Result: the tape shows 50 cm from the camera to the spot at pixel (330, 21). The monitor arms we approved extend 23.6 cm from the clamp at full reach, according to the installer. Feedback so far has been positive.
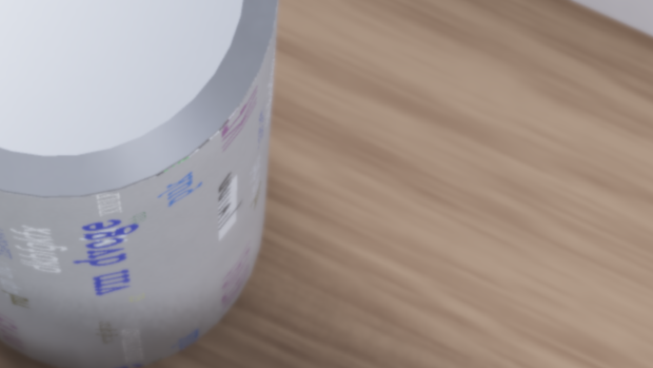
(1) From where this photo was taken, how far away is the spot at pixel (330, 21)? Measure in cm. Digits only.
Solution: 50
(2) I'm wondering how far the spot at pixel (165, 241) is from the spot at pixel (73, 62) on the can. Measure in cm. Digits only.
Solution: 4.7
